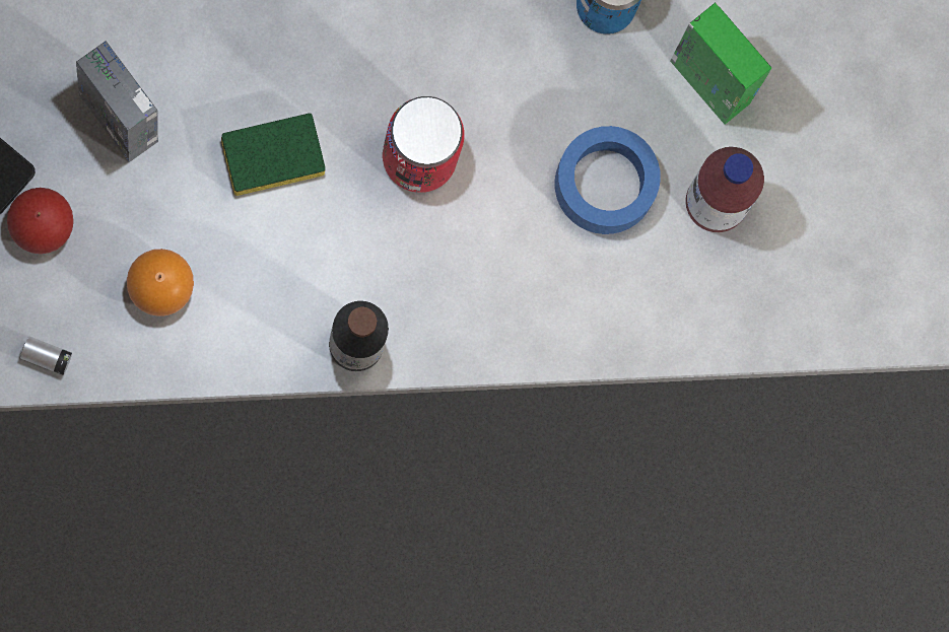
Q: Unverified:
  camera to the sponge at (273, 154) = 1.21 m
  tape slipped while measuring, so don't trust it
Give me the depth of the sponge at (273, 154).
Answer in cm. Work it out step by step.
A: Physical span ~ 7.0 cm
Edges: (266, 123), (280, 185)
Span in pixels = sqrt((280 - 266)**2 + (185 - 123)**2) = 64 px
Focal length ~ 4410 px
Distance from the camera = focal length * physical span / span in pixels = 4410 * 7.0 / 64 = 482.3 cm
